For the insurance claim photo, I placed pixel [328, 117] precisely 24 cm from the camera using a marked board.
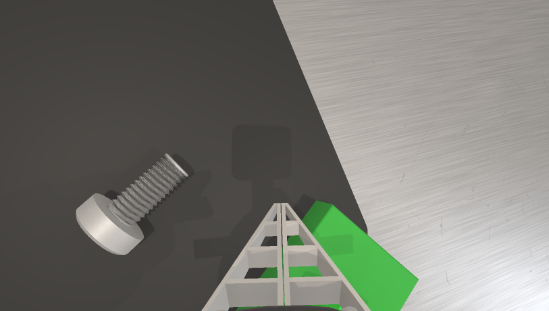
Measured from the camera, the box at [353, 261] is 21 cm away.
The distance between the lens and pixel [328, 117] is 24 cm.
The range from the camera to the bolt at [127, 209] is 17.3 cm.
